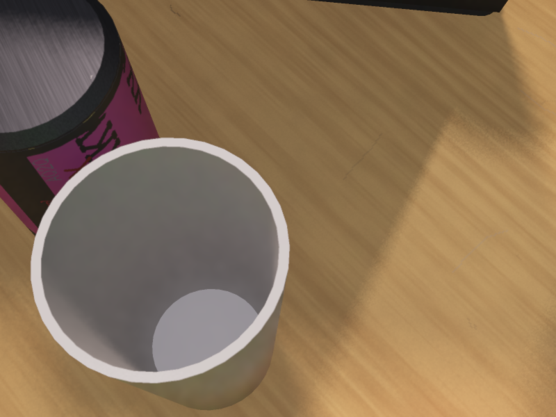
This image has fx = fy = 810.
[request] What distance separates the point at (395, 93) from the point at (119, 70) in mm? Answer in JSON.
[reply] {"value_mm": 165}
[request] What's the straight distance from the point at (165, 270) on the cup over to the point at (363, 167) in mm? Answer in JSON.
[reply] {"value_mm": 106}
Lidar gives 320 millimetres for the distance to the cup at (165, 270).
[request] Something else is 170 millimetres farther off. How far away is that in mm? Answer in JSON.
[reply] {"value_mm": 490}
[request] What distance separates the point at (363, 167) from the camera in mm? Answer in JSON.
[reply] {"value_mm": 369}
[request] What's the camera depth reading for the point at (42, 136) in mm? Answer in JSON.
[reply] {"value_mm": 247}
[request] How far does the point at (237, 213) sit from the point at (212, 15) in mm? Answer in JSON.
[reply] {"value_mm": 167}
